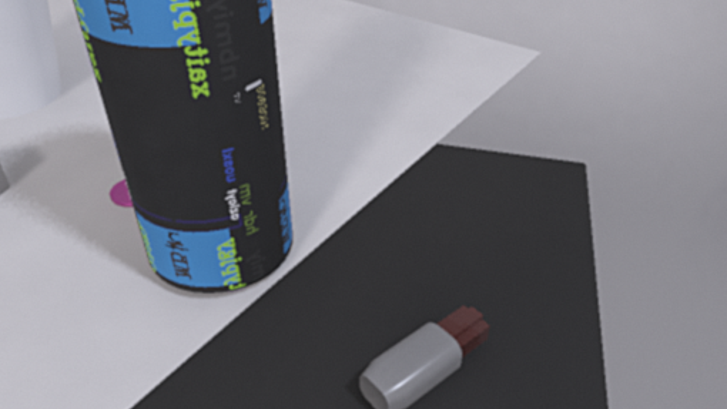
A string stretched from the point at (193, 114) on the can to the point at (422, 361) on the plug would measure 9.6 centimeters.
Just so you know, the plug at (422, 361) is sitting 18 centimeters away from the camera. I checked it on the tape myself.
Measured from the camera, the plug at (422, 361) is 18 centimeters away.
